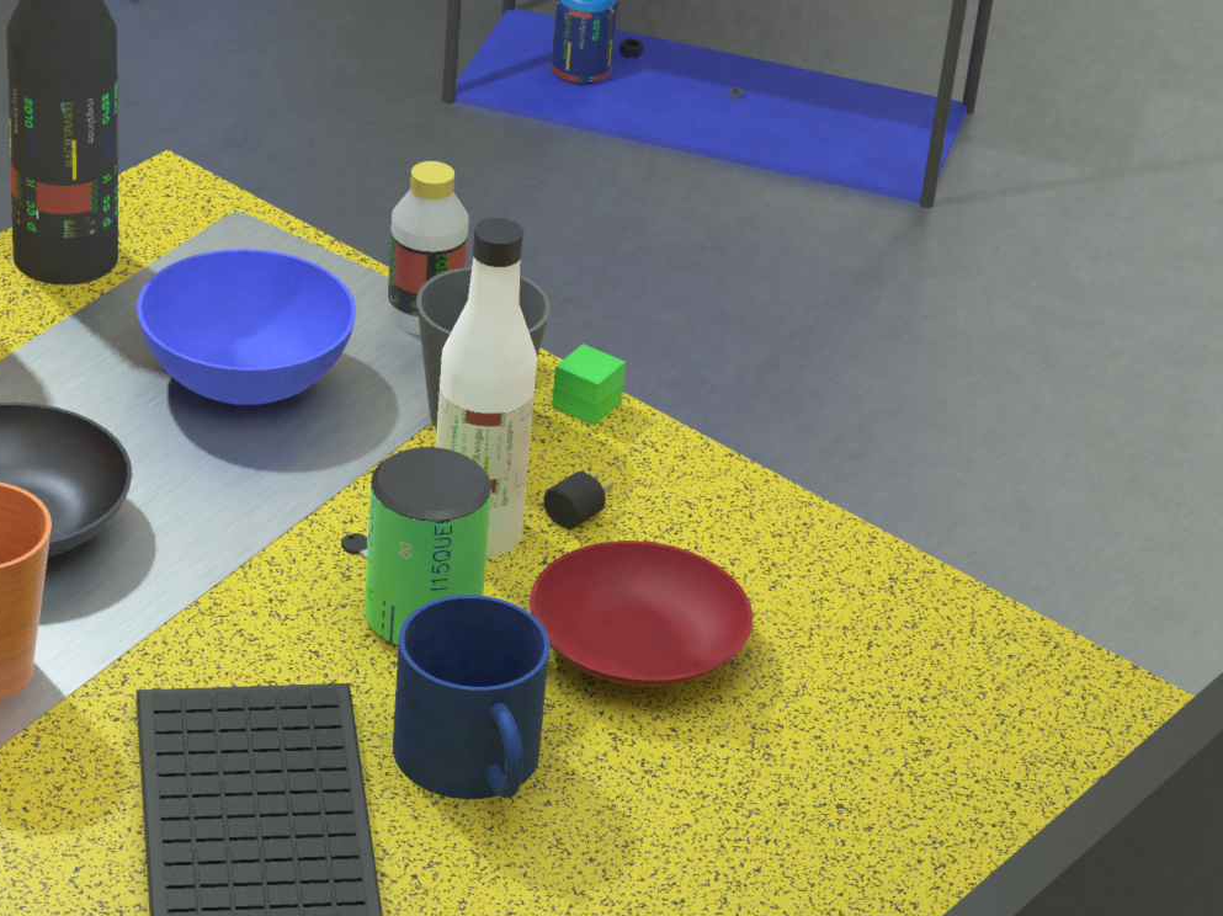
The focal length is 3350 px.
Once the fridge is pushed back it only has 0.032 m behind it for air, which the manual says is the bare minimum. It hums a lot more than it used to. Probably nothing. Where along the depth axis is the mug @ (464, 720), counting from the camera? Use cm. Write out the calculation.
True size ≈ 12.3 cm
Opposite edges: (464, 798), (476, 594)
Size in pixels = √((476 - 464)² + (798 - 594)²) = 204 px
Distance = focal length × true size / size in pixels = 3350 × 12.3 / 204 = 202.0 cm
